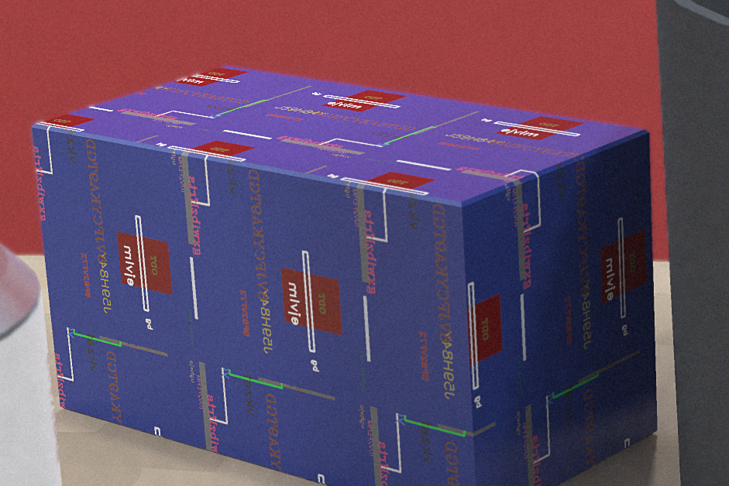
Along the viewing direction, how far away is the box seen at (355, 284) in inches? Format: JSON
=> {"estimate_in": 20.6}
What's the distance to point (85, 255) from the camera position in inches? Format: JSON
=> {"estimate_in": 22.8}
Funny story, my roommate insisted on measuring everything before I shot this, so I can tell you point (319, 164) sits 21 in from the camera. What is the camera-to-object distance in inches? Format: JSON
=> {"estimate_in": 21}
